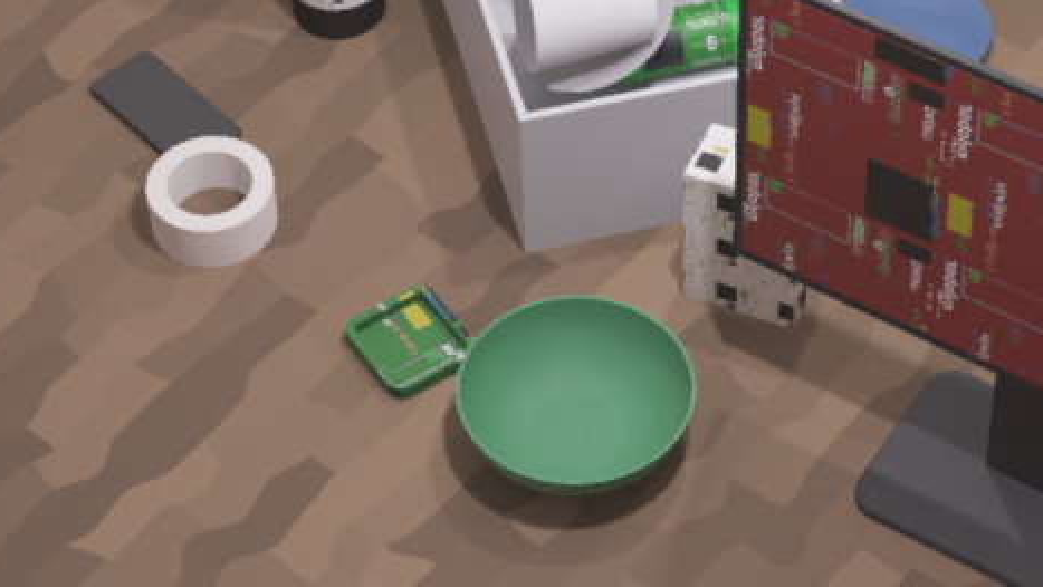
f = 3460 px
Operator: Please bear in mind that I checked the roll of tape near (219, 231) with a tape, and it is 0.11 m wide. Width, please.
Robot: 0.11 m
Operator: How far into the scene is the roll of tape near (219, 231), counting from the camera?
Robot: 2.96 m
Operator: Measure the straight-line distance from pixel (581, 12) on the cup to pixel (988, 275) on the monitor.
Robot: 0.51 m
